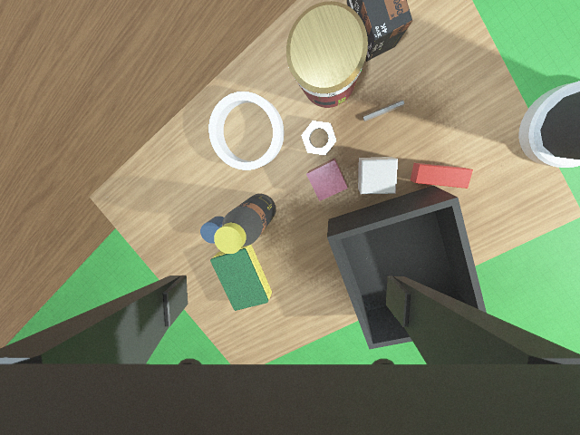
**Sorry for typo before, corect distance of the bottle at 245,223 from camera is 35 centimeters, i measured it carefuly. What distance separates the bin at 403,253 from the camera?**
45.6 centimeters.

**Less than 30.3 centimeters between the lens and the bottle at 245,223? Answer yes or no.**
No.

